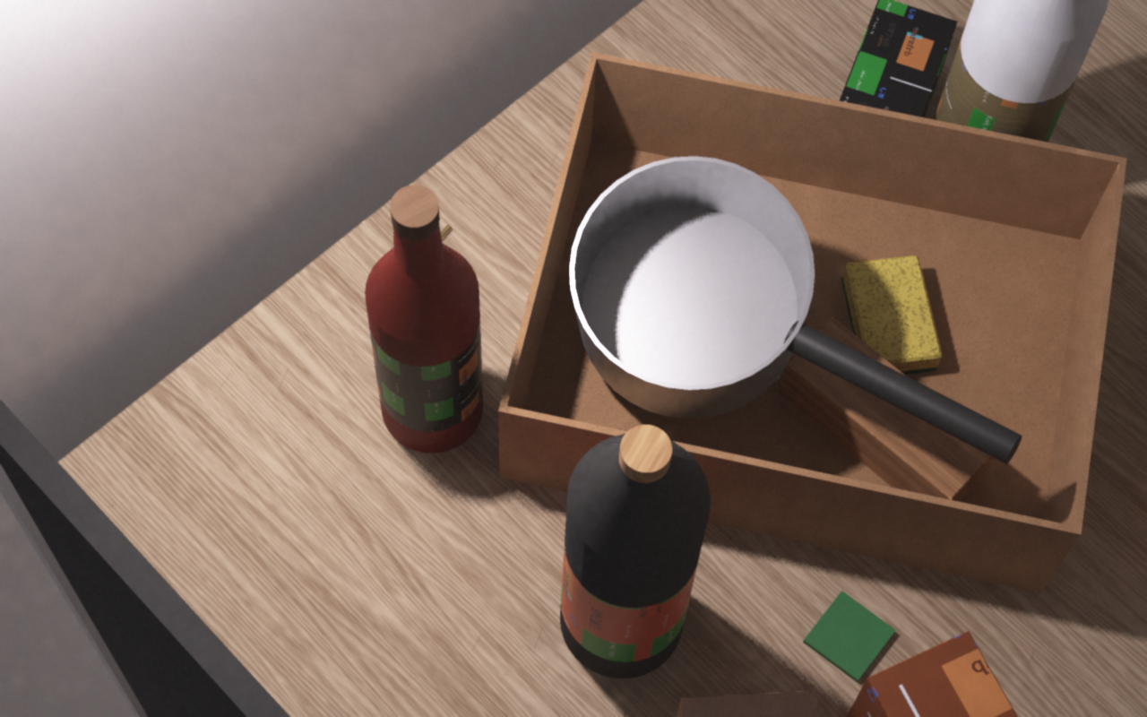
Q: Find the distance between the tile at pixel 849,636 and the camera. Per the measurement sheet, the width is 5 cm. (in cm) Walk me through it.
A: True span = 5.0 cm (given)
Opposite edges: (822, 616), (875, 655)
Span in pixels = √((875 - 822)² + (655 - 616)²) = 66 px
Focal length ≈ 2080 px
Depth = focal length · true span / span in pixels = 2080 · 5.0 / 66 = 157.6 cm
